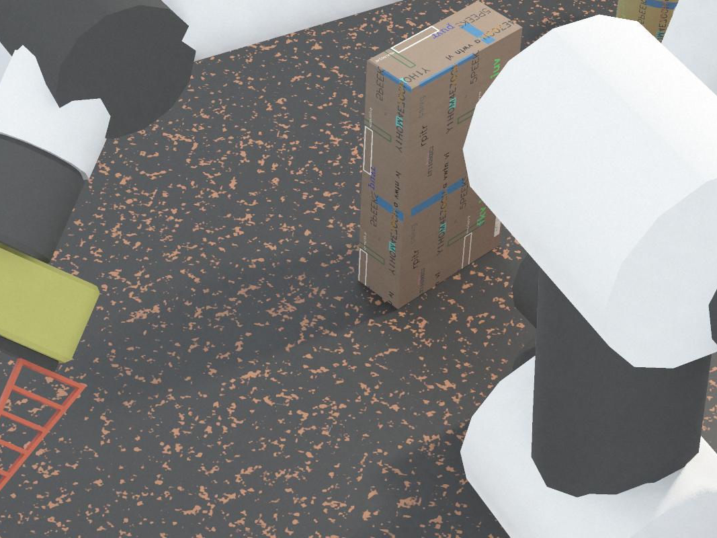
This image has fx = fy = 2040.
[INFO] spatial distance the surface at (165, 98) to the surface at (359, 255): 33.9 cm
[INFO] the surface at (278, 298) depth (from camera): 134.7 cm
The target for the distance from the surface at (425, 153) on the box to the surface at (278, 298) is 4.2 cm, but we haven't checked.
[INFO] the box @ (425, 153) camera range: 126.8 cm
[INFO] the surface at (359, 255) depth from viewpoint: 134.7 cm
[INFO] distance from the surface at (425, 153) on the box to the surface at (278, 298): 15.3 cm
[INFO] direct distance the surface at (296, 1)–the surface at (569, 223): 23.2 cm
